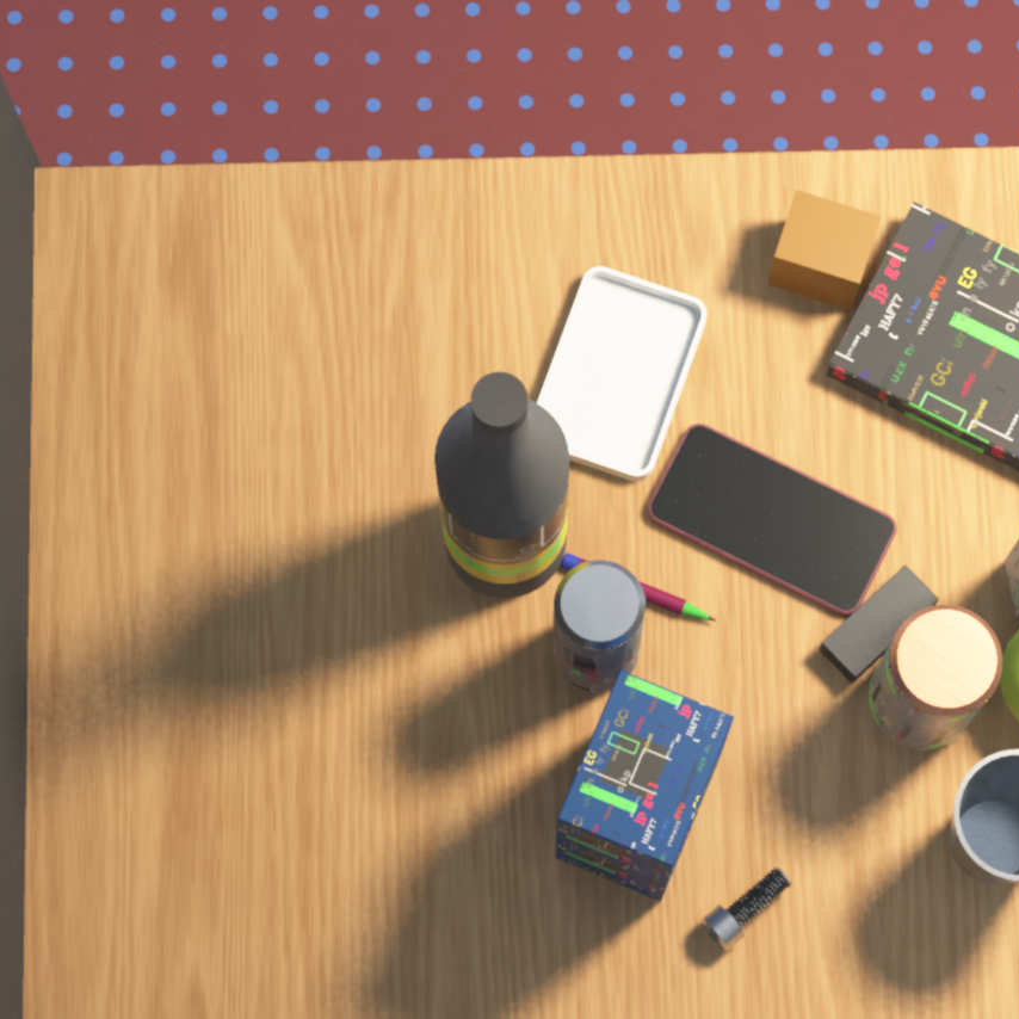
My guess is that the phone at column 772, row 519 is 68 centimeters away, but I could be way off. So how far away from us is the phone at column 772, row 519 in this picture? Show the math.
True size ≈ 7.0 cm
Endpoints: (747, 568), (796, 469)
Size in the image = √((796 - 747)² + (568 - 469)²) = 110 px
Focal length ≈ 2910 px
Distance from the camera = focal length × true size / size in the image = 2910 × 7.0 / 110 = 185.2 cm
